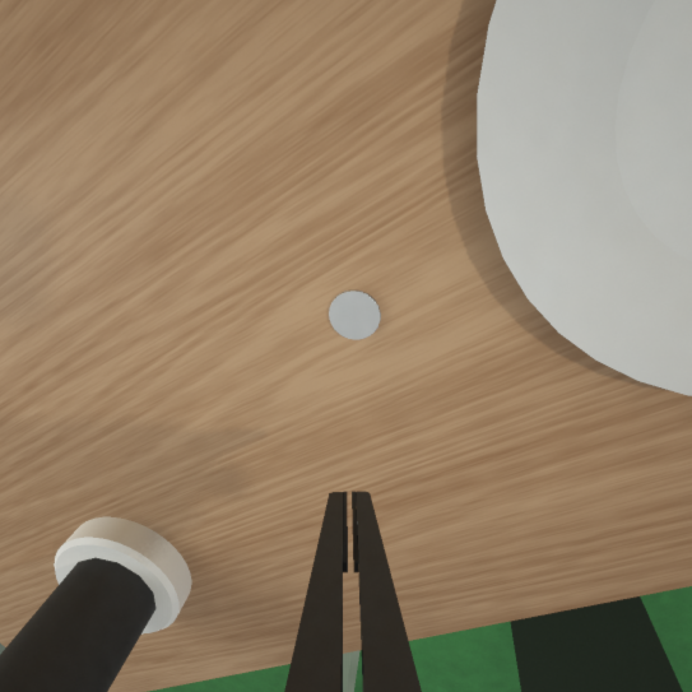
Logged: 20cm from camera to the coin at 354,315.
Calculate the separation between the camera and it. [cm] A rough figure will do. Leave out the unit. 20
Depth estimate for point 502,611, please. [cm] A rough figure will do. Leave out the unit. 26
